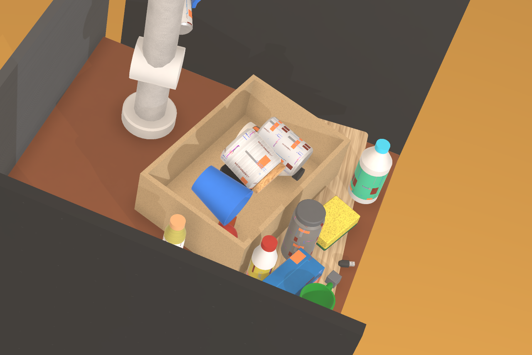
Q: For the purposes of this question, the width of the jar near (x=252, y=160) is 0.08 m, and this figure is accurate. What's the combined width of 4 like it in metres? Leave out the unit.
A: 0.32
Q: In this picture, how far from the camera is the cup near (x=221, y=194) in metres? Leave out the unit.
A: 1.56
